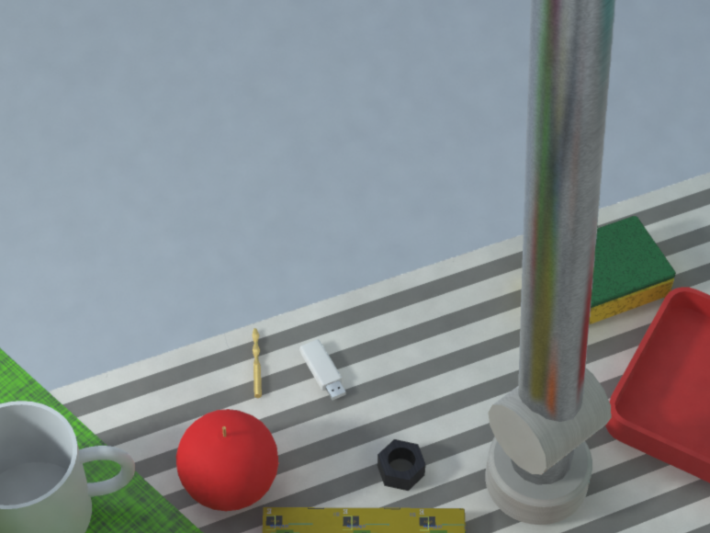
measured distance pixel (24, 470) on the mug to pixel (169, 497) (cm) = 11.2
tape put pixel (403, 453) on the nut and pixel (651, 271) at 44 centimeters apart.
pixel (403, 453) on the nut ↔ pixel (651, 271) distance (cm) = 44
